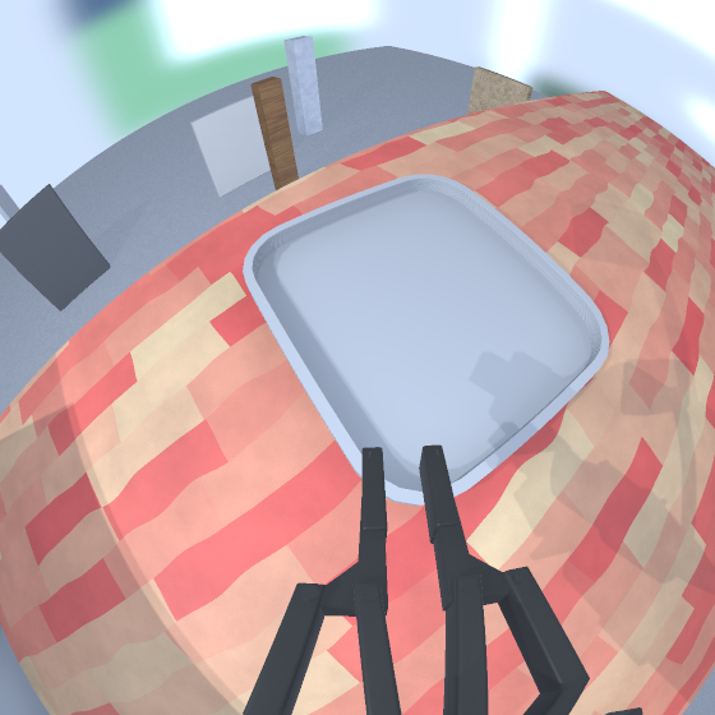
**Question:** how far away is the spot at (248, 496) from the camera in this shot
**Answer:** About 18.8 cm.

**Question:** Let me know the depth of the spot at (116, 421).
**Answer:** About 21.1 cm.

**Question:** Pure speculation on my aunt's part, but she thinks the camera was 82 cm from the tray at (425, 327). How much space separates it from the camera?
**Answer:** About 23.4 cm.

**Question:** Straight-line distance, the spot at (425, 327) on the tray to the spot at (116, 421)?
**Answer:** About 24.9 cm.

